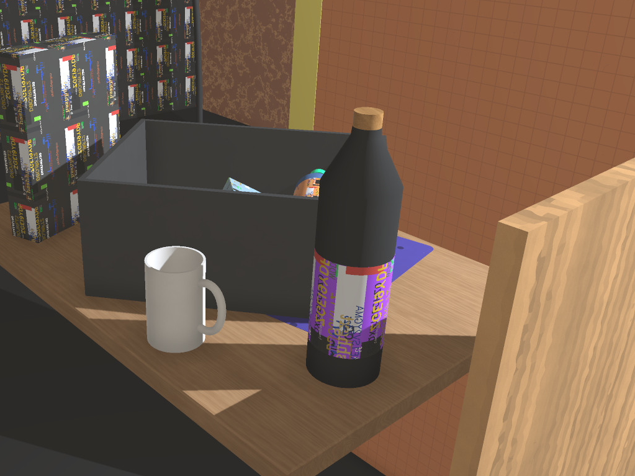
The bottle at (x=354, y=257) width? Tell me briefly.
Approximately 3 inches.

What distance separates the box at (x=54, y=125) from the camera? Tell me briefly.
44 inches, roughly.

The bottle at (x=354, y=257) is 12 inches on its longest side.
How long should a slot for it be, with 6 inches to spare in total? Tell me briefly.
That comes to 18 inches.

